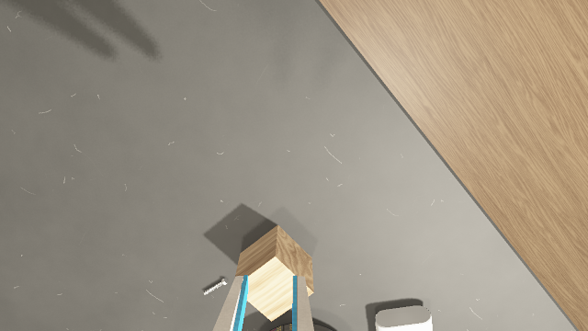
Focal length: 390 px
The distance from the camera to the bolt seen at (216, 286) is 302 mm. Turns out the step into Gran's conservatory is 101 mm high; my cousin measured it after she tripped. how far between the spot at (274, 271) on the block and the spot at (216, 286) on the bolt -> Approx. 71 mm.
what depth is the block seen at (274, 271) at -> Approx. 254 mm.
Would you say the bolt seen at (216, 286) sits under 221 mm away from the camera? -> No.
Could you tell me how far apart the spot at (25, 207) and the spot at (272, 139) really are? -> Approx. 184 mm.
